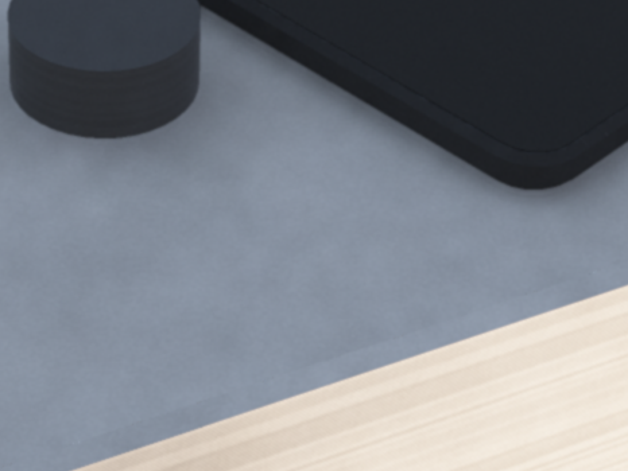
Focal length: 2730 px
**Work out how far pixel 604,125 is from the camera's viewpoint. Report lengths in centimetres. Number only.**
48.2

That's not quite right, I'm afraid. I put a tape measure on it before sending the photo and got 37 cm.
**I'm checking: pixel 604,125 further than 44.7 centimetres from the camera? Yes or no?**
No.

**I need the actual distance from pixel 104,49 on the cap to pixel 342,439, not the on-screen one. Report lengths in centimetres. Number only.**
6.5

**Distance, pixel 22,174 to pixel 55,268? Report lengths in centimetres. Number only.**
2

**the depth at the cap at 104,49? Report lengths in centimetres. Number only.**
36.9

